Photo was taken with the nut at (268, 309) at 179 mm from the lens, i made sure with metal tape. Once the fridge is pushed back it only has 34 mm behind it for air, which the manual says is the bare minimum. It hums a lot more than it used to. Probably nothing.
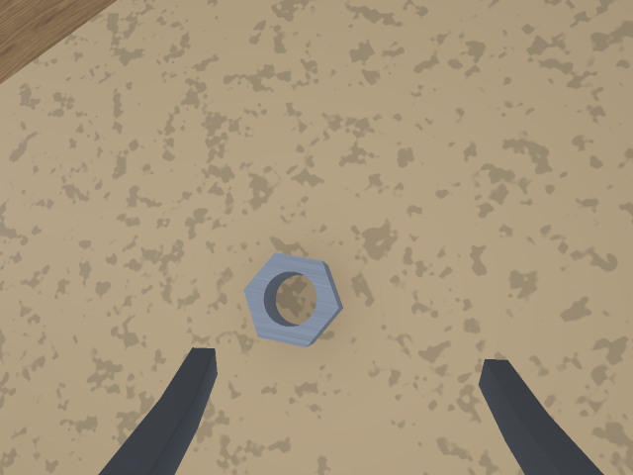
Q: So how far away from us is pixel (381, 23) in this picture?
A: 212 mm
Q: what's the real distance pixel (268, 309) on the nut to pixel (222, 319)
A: 33 mm
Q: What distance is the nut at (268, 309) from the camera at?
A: 179 mm
